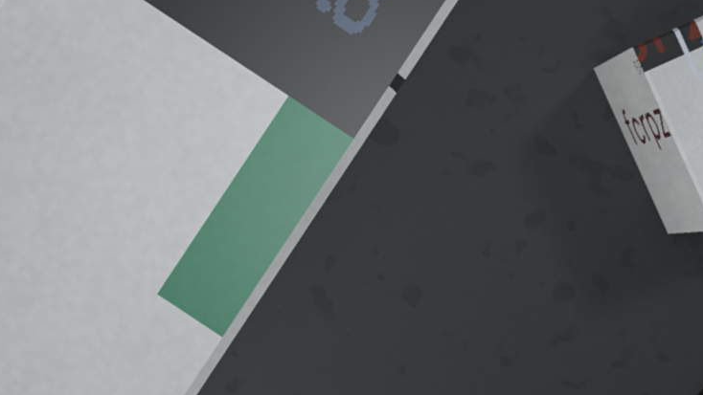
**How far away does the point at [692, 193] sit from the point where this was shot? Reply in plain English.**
Close to 377 millimetres.

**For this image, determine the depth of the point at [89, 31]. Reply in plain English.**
116 millimetres or so.

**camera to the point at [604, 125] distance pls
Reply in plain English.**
Maybe 413 millimetres.

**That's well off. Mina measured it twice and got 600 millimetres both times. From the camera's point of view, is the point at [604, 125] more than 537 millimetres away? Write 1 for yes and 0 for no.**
1

